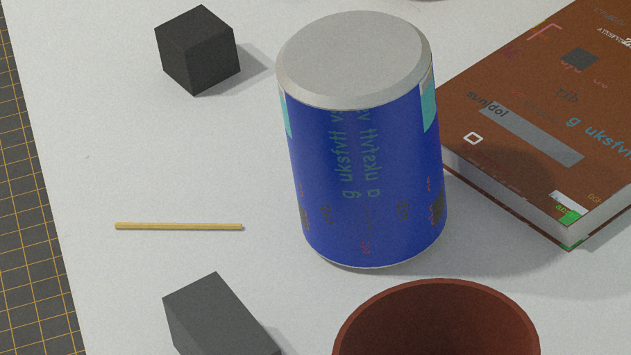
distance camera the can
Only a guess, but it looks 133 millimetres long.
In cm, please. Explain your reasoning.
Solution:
True size ≈ 12.6 cm
Opposite edges: (345, 12), (387, 266)
Size in the image = √((387 - 345)² + (266 - 12)²) = 257 px
Focal length ≈ 1760 px
Depth = focal length · true size / size in the image = 1760 · 12.6 / 257 = 86.3 cm
